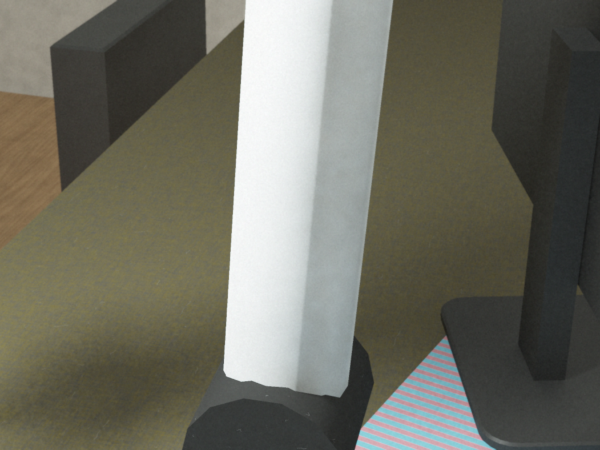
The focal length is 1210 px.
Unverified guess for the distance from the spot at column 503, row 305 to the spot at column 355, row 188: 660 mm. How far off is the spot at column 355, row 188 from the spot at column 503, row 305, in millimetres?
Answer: 489 mm.
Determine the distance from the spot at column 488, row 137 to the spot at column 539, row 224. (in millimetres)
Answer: 529 mm.
